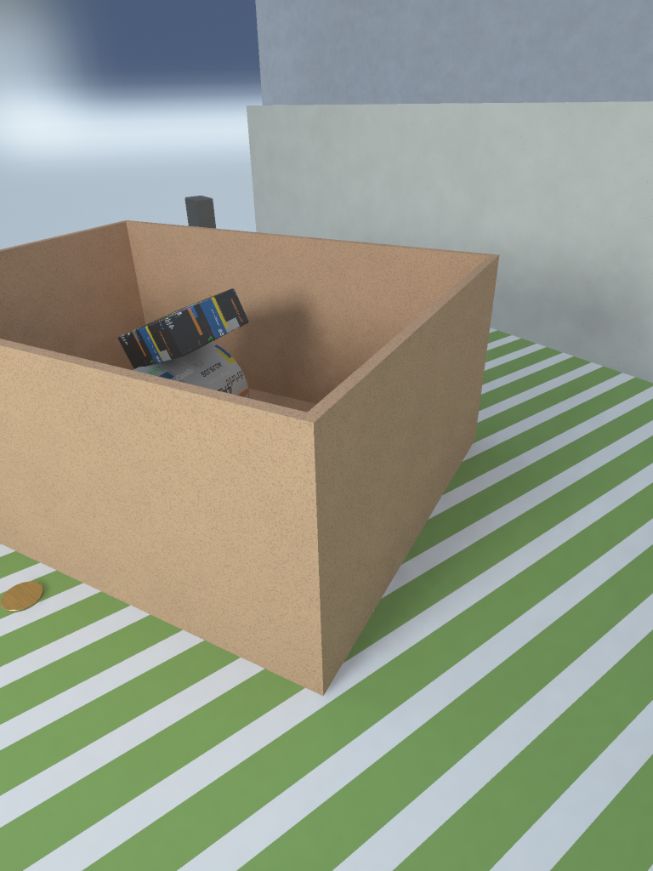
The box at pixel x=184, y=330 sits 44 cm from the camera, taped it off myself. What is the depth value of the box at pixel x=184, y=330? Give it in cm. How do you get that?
Depth = 44.0 cm (your figure)
There's nothing to calculate: the depth is 44.0 cm.
